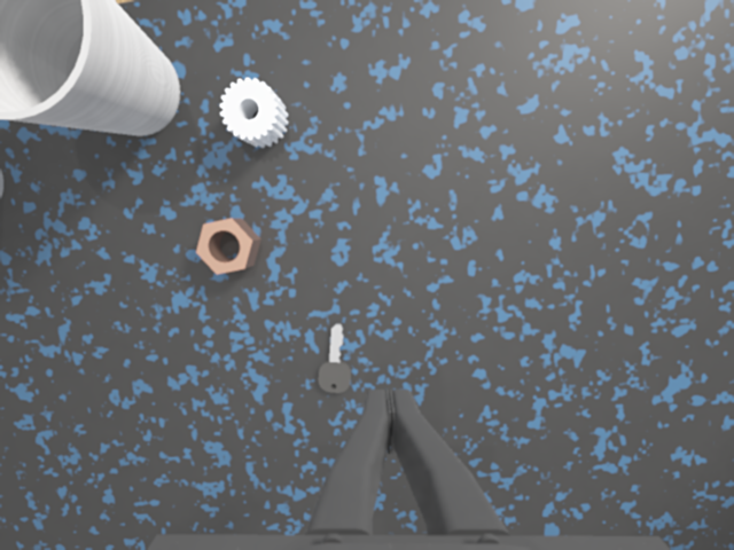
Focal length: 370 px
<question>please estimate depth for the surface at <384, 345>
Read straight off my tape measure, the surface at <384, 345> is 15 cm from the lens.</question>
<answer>15 cm</answer>
